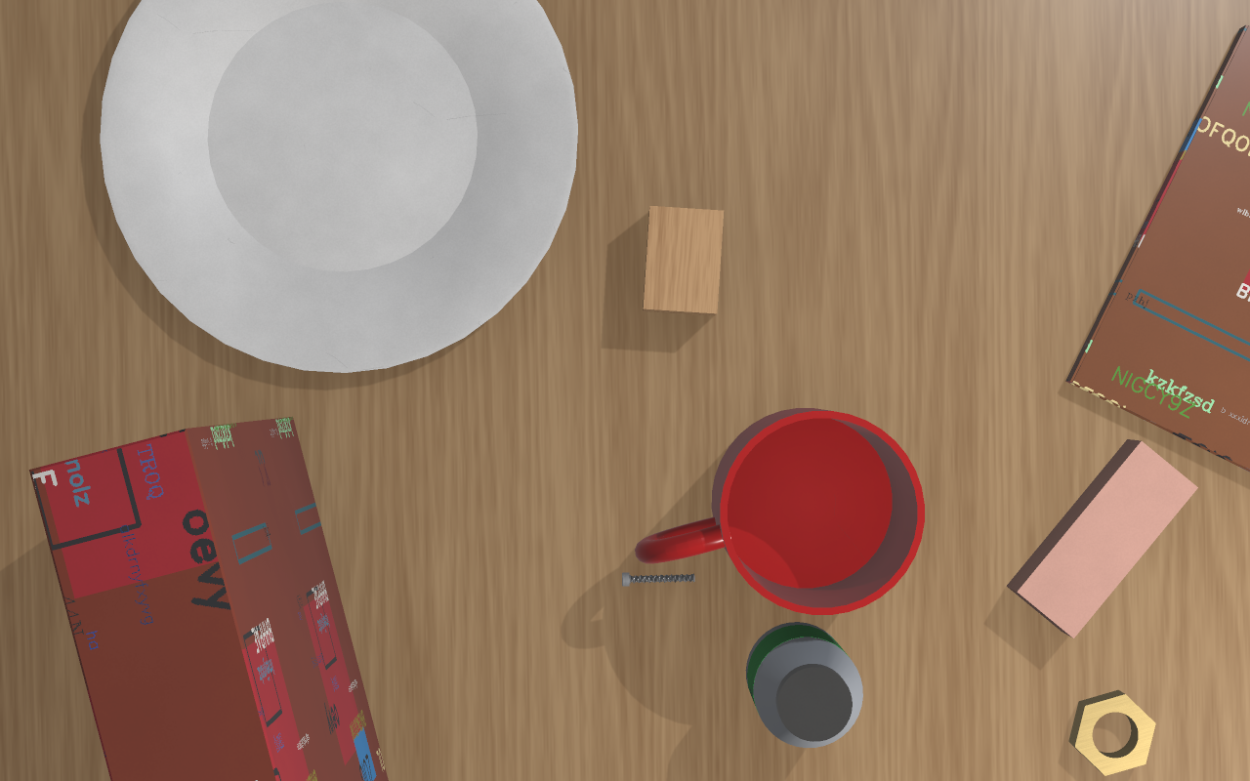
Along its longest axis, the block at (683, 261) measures 4.5cm.
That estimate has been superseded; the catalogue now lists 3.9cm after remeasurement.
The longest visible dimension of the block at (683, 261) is 3.9cm.
